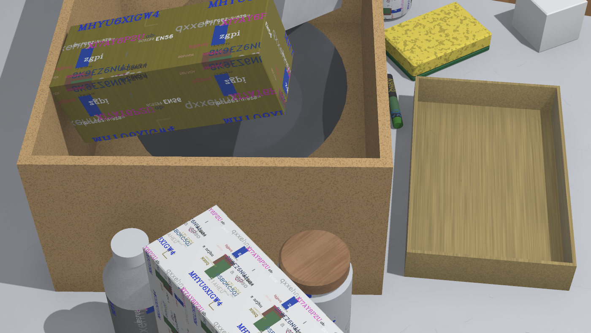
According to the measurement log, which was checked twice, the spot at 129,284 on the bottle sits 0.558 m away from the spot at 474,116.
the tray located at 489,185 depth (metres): 1.259
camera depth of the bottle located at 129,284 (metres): 1.005
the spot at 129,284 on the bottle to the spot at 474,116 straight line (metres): 0.558
